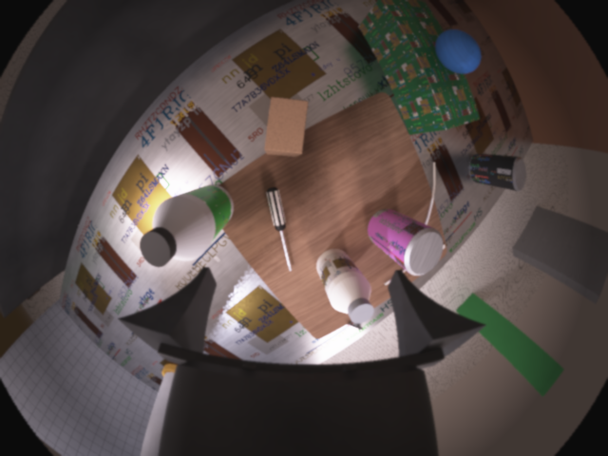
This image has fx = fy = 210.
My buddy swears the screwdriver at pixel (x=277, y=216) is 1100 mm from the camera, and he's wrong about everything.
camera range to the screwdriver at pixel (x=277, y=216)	301 mm.
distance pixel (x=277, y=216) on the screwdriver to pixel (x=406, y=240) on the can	178 mm.
